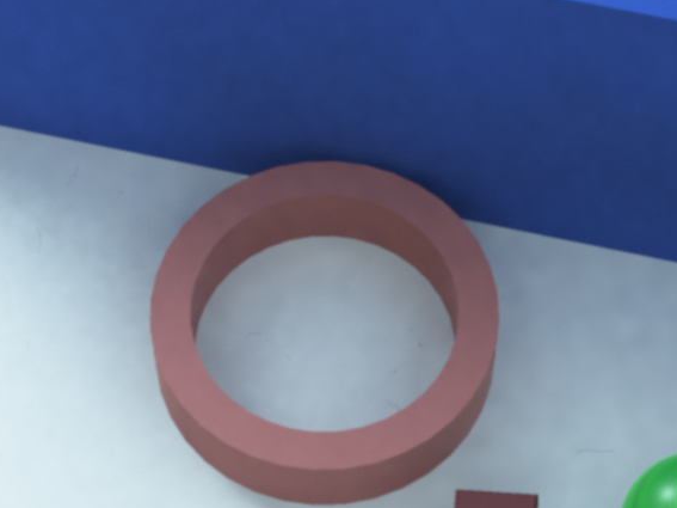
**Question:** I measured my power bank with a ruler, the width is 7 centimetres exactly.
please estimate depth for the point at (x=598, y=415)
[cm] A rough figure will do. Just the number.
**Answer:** 70

